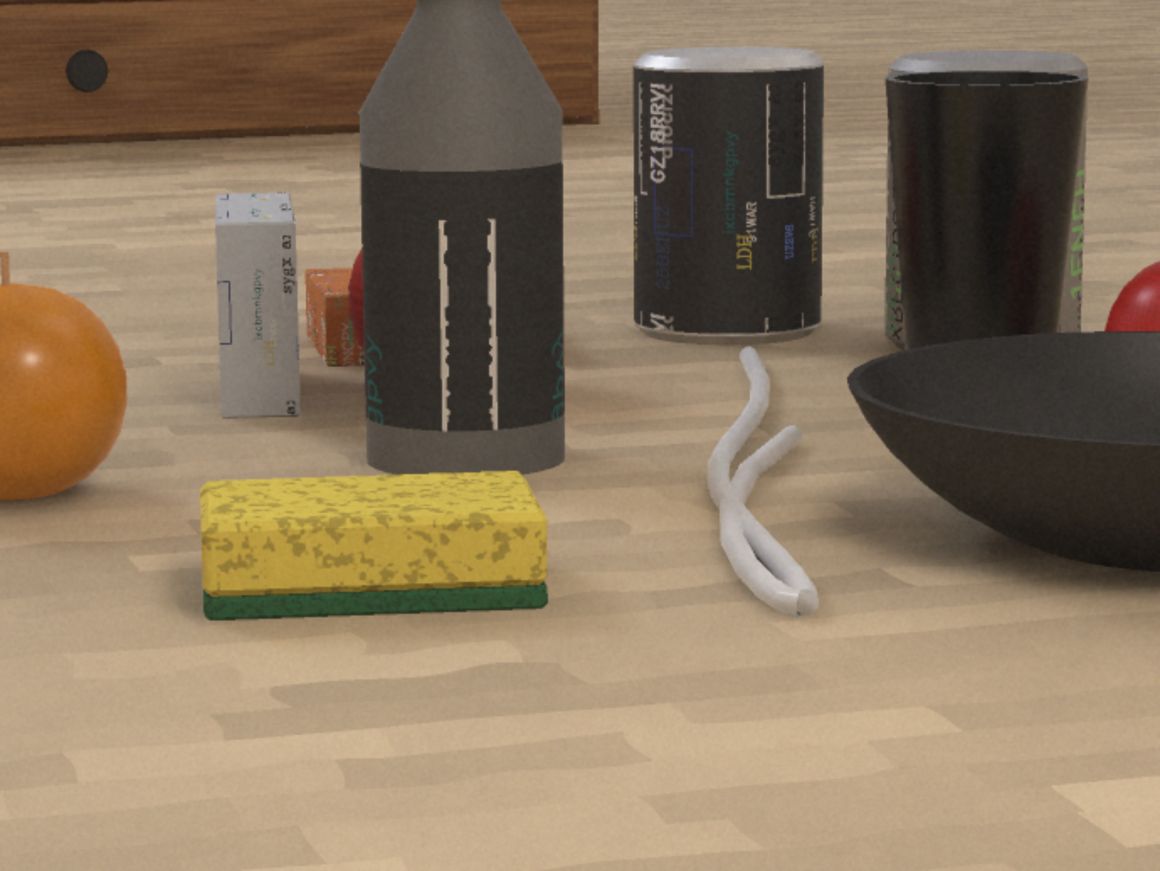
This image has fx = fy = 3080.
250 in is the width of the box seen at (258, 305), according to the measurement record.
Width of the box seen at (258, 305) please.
About 1 in, going by the photo. Is 250 in a typo?
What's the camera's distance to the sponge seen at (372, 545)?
Roughly 30.4 in
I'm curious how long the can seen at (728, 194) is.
Roughly 4.4 in
